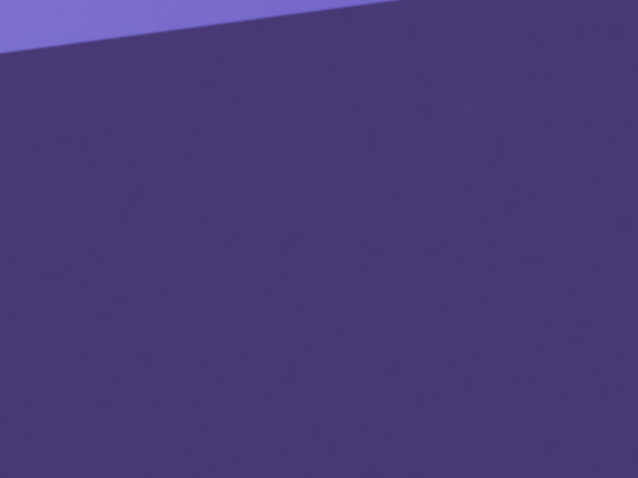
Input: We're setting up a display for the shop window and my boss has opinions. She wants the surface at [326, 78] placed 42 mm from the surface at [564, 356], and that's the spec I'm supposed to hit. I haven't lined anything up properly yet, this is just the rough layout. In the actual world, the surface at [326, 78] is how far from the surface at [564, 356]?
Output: Around 62 mm.
